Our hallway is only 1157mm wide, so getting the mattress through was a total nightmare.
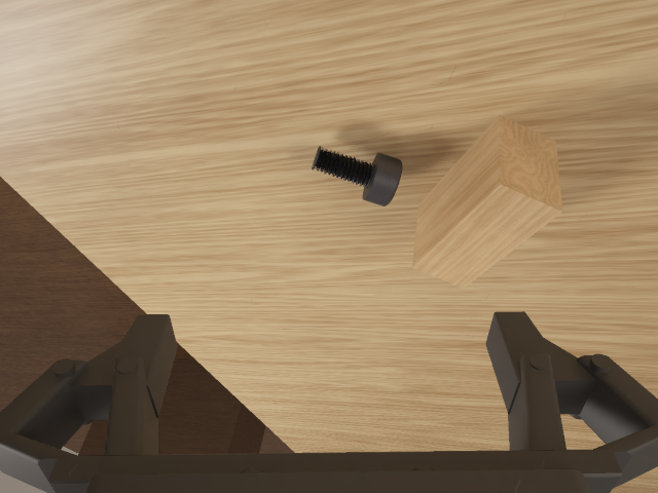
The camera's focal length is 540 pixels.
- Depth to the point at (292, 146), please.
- It's 259mm away.
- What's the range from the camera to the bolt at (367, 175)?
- About 245mm.
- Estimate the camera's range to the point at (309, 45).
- 213mm from the camera.
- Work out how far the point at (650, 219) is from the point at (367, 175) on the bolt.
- My estimate is 136mm.
